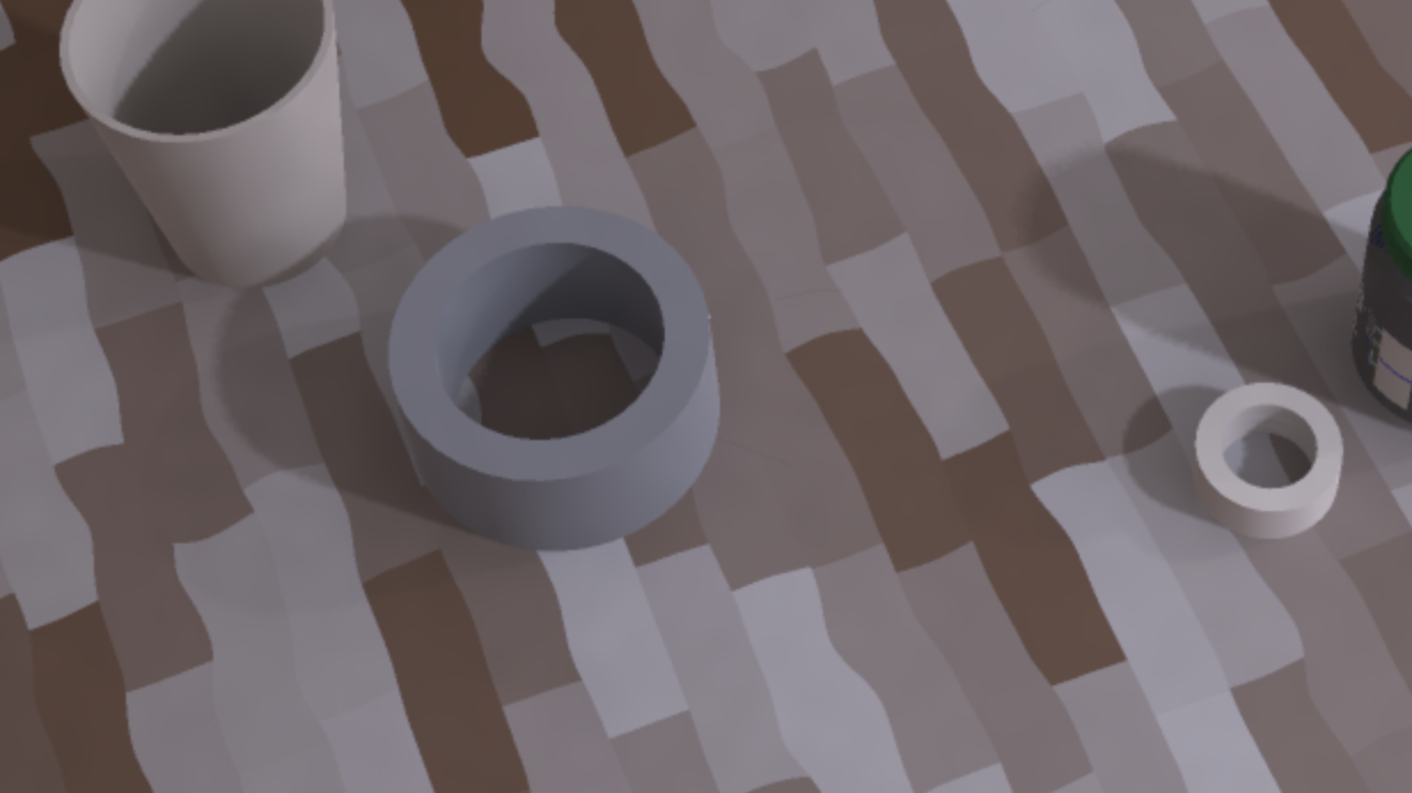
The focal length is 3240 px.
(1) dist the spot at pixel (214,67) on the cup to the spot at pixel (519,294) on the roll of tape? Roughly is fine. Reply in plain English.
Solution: 5 inches
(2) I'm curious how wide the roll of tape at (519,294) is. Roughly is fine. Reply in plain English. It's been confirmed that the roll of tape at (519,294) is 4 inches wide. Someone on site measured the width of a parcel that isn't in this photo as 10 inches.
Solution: No need to estimate: it's 4 inches.
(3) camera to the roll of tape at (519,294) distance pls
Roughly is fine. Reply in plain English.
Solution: Depth: 43 inches.
